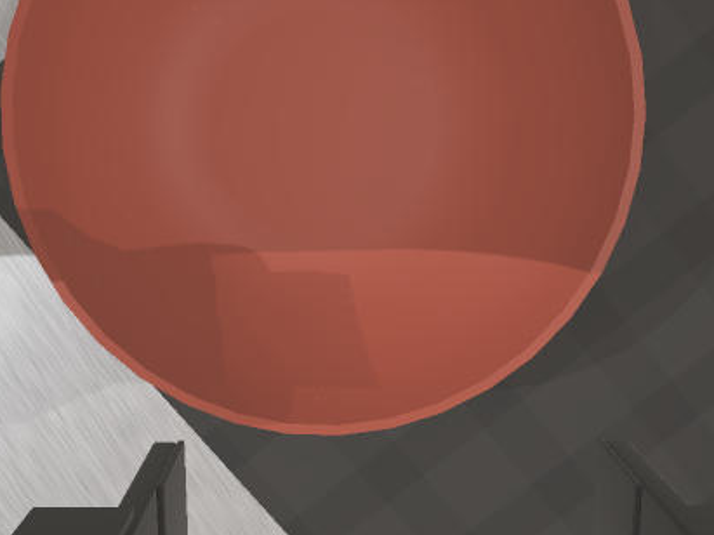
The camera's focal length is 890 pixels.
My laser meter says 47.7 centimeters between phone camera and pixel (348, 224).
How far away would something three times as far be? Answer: 143.1 centimeters
